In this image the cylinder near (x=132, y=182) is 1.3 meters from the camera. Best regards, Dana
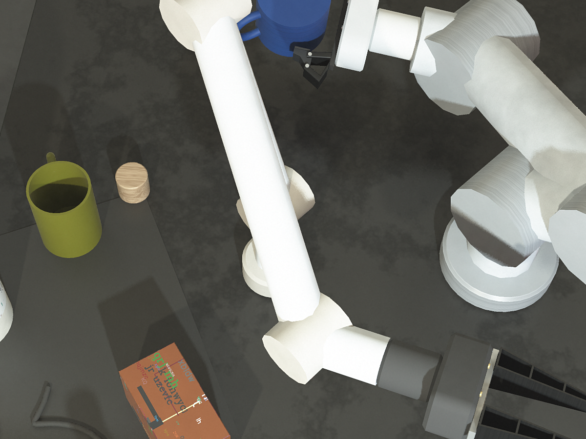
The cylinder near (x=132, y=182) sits 1.3 meters from the camera.
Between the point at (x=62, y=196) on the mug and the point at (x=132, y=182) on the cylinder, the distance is 0.085 meters.
